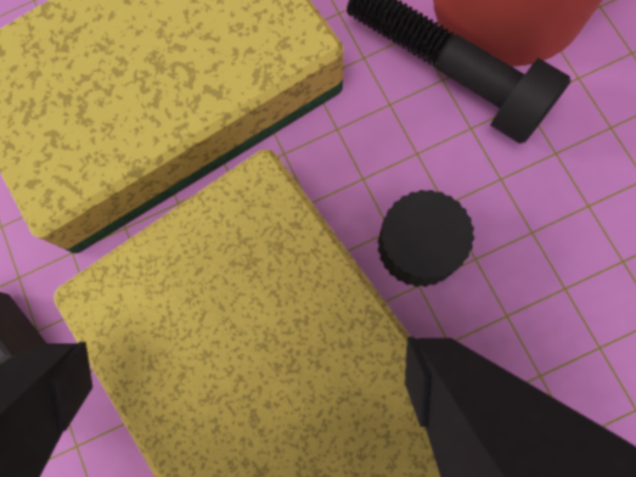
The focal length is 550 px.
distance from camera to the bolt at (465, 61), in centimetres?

16.9 centimetres.

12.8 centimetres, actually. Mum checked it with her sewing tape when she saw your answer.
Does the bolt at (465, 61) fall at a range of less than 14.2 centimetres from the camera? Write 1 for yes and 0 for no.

1

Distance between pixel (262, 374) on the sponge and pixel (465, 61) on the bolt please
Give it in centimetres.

8.2 centimetres.

